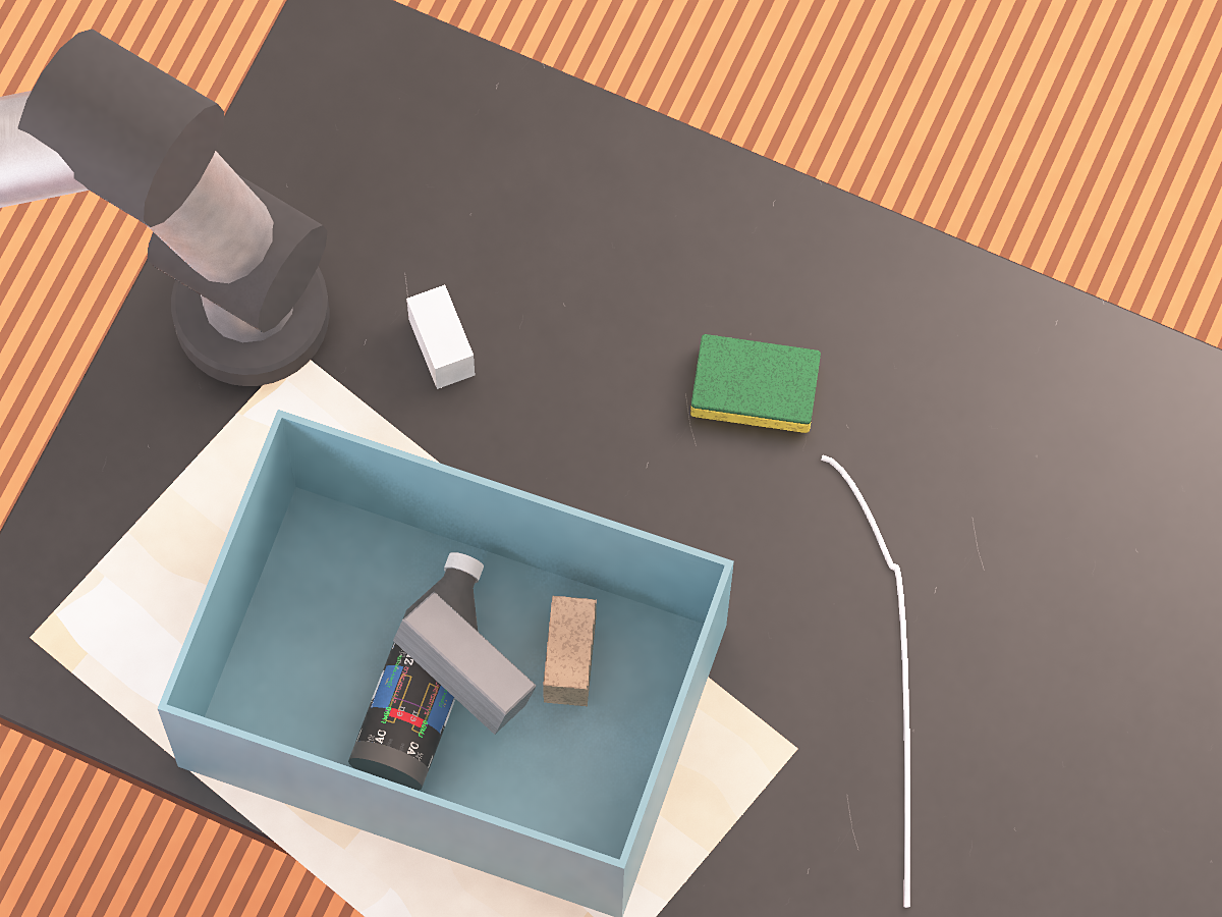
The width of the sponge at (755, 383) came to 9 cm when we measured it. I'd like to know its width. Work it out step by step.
Physical size = 9.0 cm (given)
No estimate is needed, so the answer is 9.0 cm.
